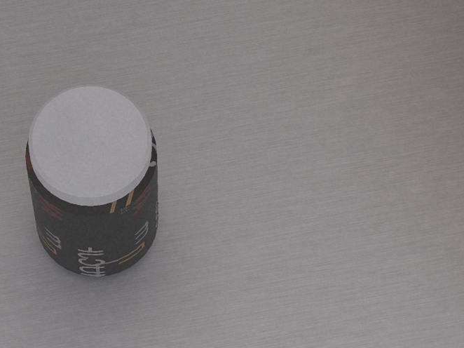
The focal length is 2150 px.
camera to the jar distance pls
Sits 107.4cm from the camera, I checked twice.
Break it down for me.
Distance from the camera ~ 107.4 cm (given)
There's nothing to calculate: the depth is 107.4 cm.
